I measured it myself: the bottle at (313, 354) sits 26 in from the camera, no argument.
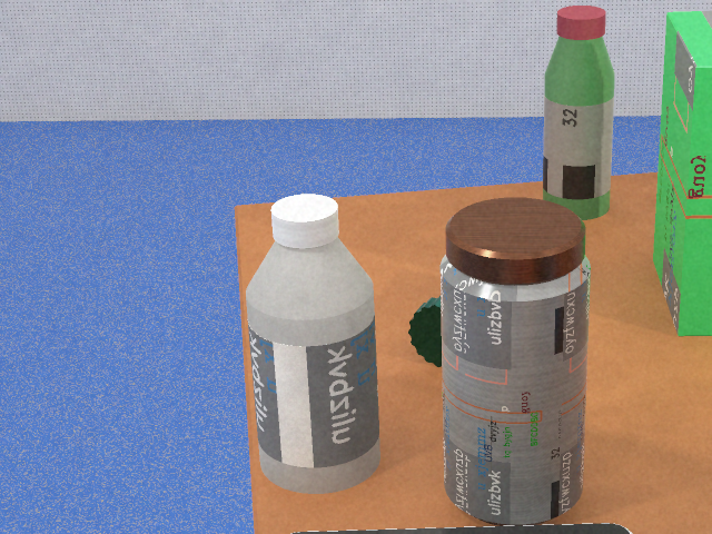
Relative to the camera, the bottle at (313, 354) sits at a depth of 26 in.
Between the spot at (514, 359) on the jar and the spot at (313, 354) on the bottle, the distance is 3.8 in.
